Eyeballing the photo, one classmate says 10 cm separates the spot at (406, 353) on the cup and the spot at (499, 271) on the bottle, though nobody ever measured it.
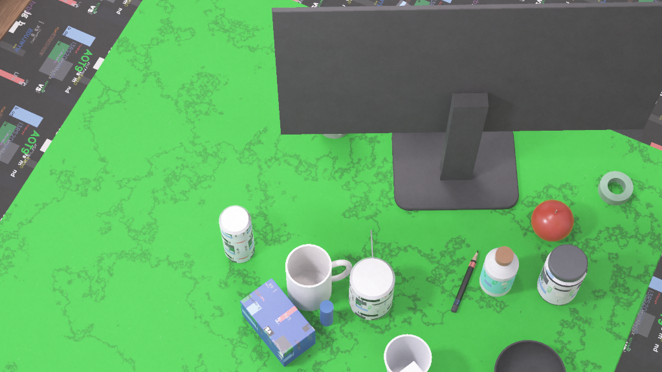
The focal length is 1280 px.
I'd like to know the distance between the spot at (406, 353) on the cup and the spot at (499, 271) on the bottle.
Estimated: 20 cm.
